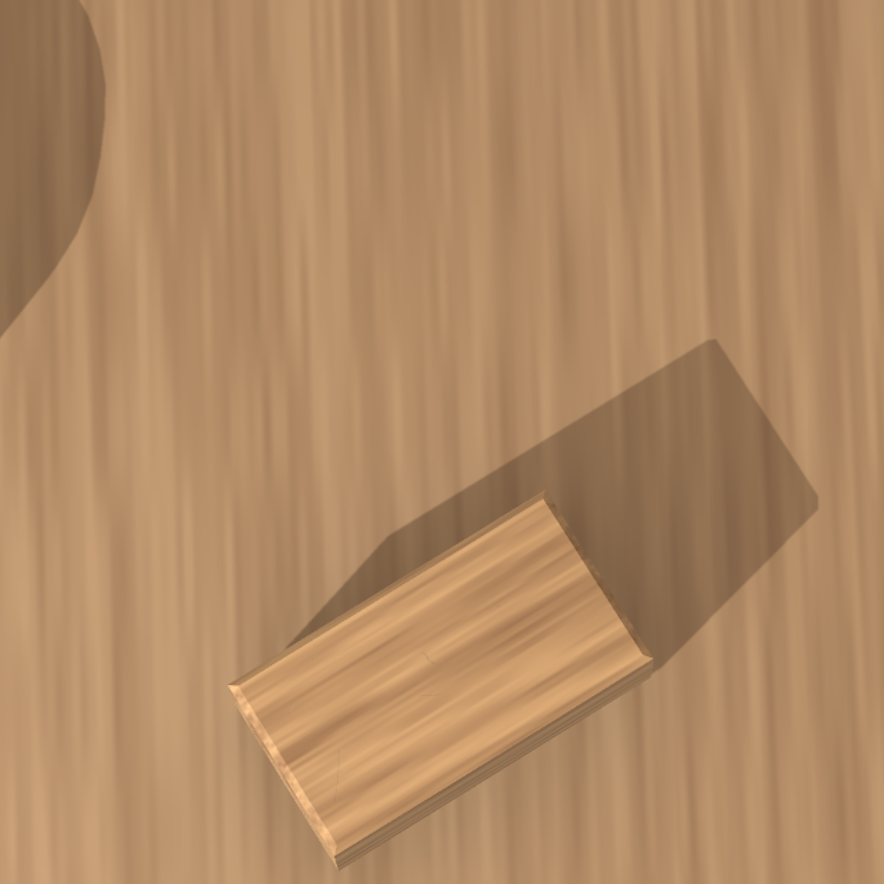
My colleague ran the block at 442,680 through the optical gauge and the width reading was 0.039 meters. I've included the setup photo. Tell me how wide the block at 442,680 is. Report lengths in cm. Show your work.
Real size = 3.9 cm (from the question)
So the width is 3.9 cm.
